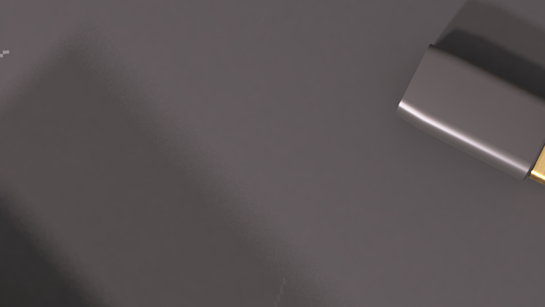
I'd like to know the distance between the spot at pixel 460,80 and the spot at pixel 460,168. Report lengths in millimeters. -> 20 mm
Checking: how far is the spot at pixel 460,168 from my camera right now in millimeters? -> 437 mm
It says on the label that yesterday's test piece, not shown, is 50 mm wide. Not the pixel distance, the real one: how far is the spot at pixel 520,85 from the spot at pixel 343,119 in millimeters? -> 39 mm
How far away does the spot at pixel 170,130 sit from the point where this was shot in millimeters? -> 440 mm
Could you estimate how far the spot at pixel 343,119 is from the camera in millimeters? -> 439 mm
